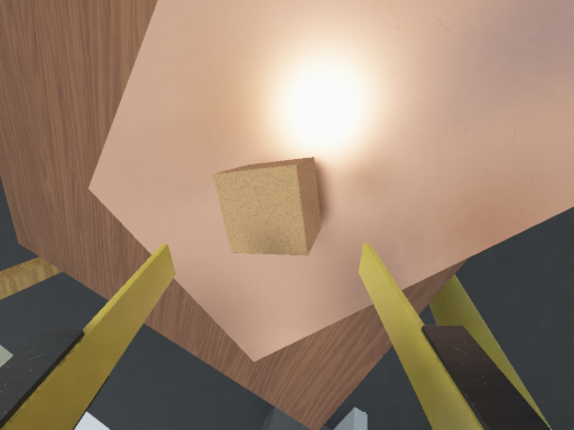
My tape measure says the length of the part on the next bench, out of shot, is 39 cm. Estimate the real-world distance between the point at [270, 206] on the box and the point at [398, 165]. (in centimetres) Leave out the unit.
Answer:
13
